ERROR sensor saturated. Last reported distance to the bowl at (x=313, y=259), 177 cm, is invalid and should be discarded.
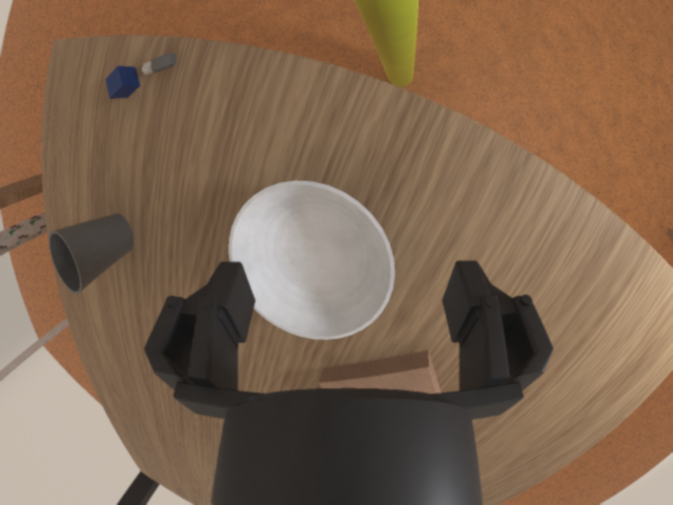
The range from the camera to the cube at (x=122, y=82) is 21.3 cm.
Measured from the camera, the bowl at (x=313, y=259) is 26.4 cm away.
